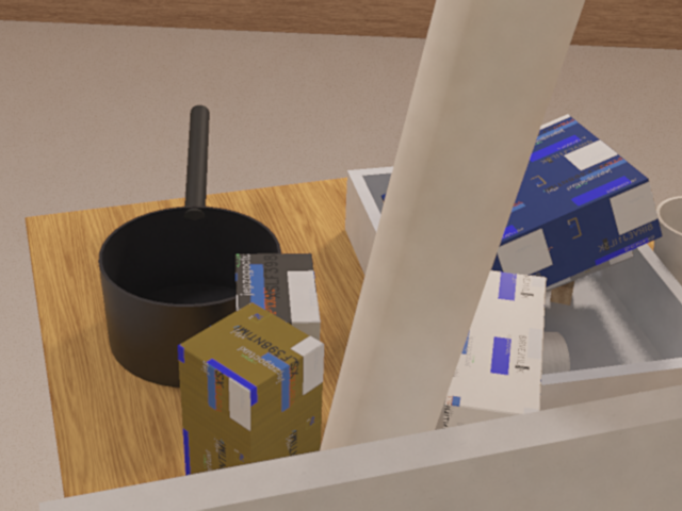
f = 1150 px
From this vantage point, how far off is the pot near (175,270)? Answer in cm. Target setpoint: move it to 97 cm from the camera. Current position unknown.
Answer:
Approximately 117.2 centimeters.
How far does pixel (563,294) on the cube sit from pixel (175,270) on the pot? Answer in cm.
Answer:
I get 39.6 centimeters.
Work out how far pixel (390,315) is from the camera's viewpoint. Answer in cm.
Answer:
That's 54.7 centimeters.
